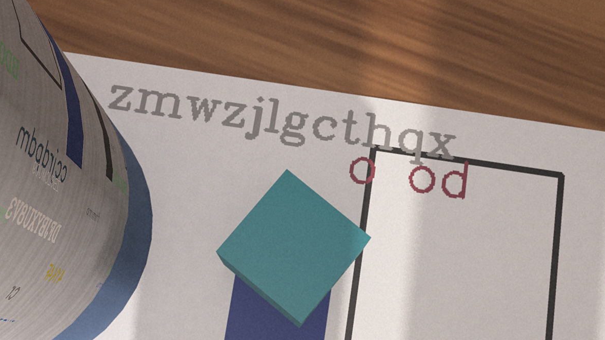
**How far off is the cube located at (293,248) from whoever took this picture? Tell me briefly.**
The cube located at (293,248) is at a depth of 22cm.

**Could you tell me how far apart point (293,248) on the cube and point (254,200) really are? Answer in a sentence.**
The direct distance between point (293,248) on the cube and point (254,200) works out to 3.7cm.

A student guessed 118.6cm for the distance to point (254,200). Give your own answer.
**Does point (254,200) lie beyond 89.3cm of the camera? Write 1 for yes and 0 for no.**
0

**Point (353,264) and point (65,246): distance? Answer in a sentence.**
The direct distance between point (353,264) and point (65,246) works out to 10.7cm.

